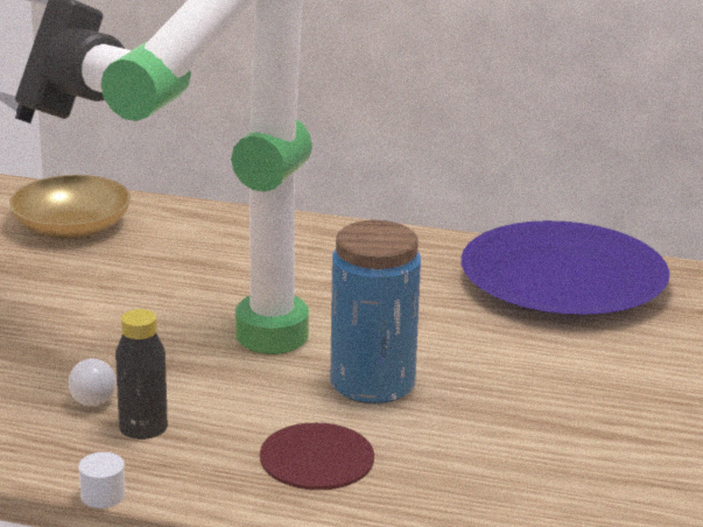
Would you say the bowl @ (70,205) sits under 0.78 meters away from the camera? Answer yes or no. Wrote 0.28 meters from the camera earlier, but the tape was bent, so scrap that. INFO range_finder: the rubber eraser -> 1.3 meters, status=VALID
no
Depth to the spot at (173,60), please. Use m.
1.35 meters
